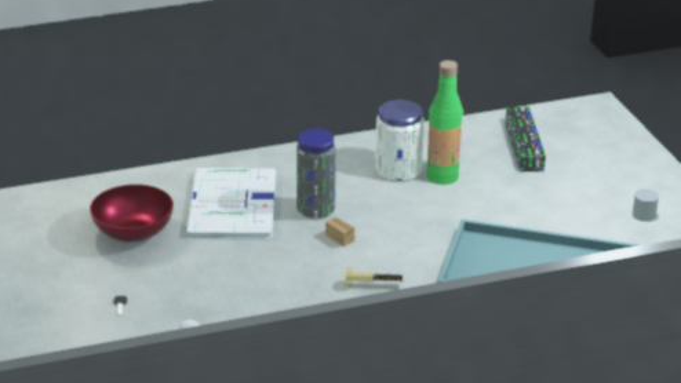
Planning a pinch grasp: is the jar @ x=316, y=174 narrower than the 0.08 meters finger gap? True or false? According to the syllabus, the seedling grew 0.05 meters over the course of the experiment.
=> True
